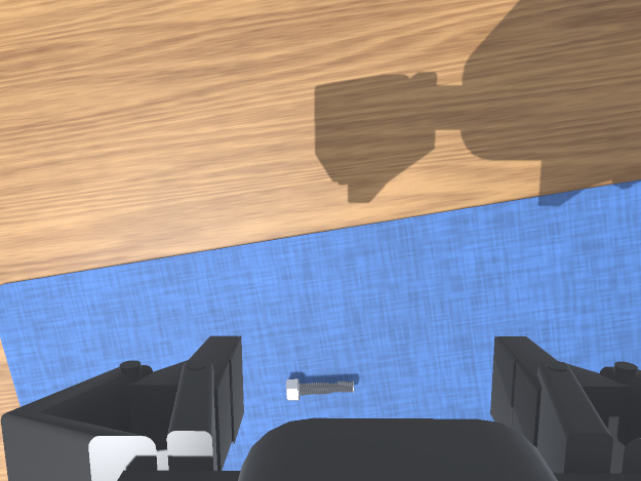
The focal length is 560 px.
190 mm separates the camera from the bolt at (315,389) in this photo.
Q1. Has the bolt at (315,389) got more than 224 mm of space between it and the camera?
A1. no

